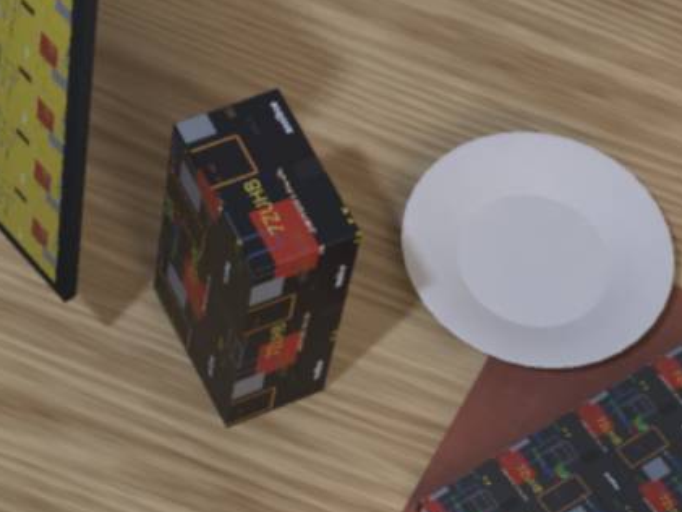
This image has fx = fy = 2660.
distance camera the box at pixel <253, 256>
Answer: 137cm
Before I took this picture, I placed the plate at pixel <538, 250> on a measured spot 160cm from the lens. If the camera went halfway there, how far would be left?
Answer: 80cm
